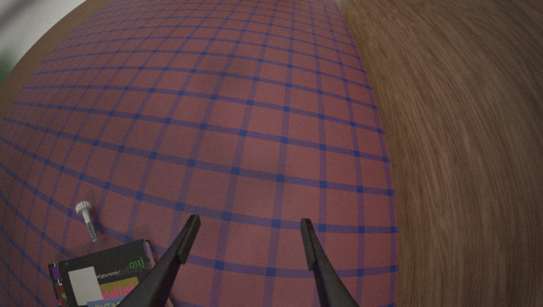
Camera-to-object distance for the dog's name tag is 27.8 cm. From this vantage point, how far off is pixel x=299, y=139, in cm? 21.7 cm.
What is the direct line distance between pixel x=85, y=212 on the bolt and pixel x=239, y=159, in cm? 16.9 cm.
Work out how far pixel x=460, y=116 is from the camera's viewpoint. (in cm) 16.8 cm.
